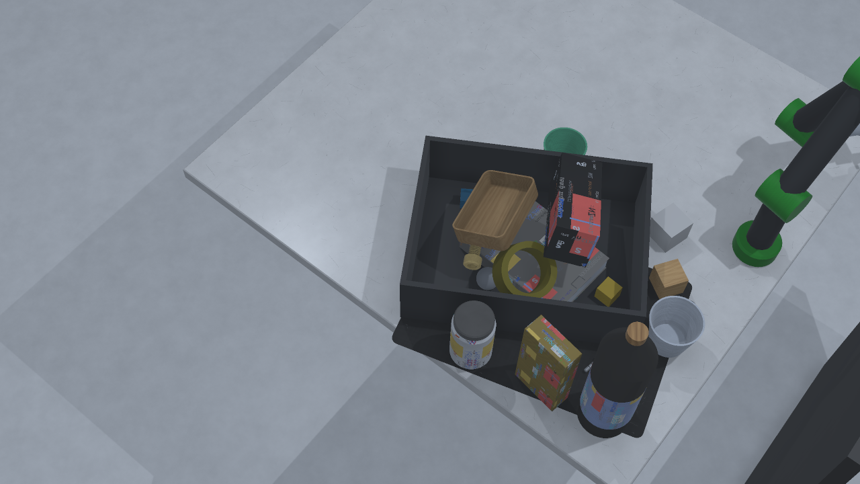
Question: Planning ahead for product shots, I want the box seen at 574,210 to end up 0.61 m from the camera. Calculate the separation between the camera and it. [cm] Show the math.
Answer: Physical size ≈ 9.1 cm
Edges: (547, 207), (600, 212)
Size in the image = sqrt((600 - 547)^2 + (212 - 207)^2) = 53 px
Focal length ≈ 1070 px
Depth = focal length * physical size / size in the image = 1070 * 9.1 / 53 = 183.7 cm
